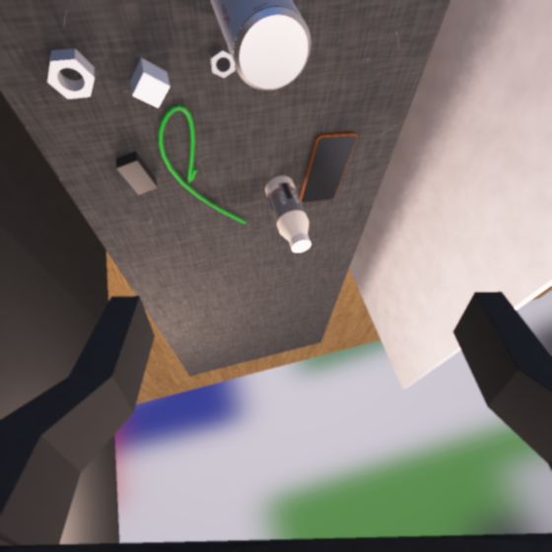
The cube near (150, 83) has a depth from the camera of 38.2 cm.
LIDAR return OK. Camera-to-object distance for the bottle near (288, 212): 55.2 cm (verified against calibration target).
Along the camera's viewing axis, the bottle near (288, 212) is 55.2 cm out.
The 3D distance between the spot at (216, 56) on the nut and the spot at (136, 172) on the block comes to 18.3 cm.
